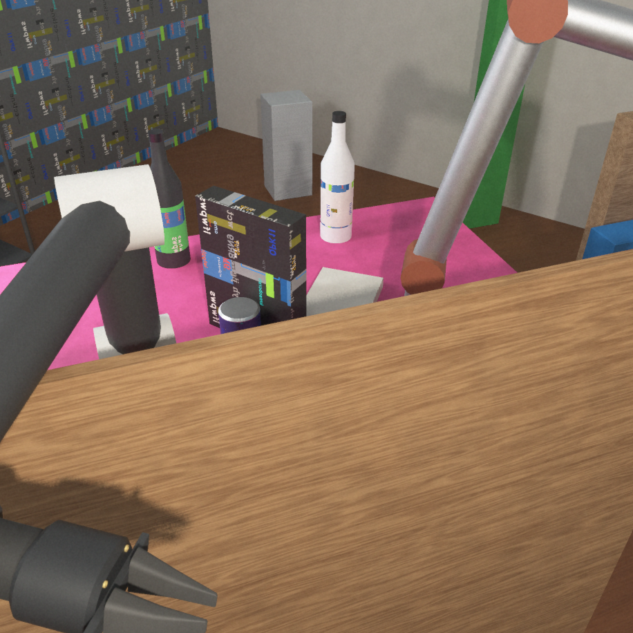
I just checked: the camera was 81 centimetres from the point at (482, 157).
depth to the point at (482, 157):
81 centimetres
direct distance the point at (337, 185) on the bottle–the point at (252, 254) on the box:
33 centimetres
